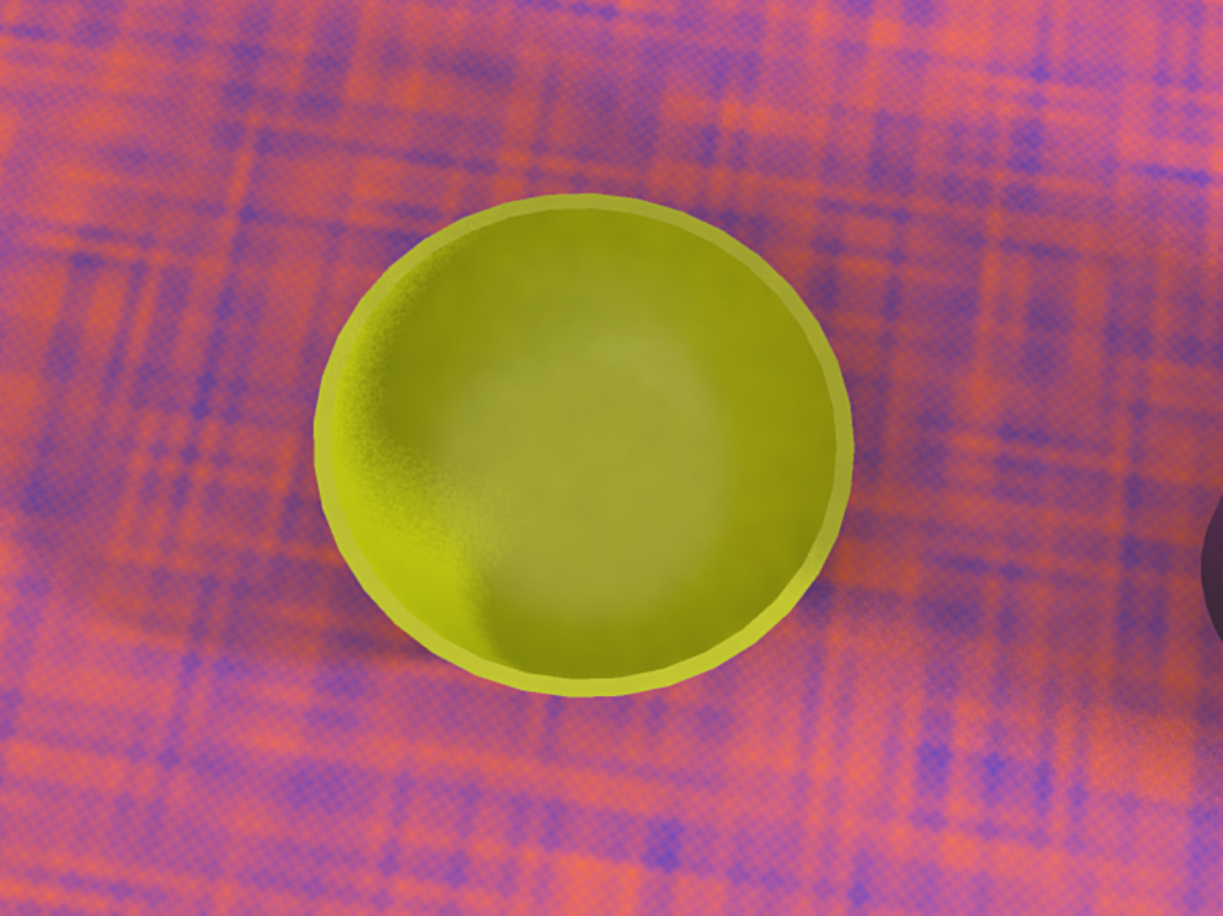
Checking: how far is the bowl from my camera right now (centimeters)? 40.9 centimeters
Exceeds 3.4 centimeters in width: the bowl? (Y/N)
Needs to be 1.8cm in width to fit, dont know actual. Y
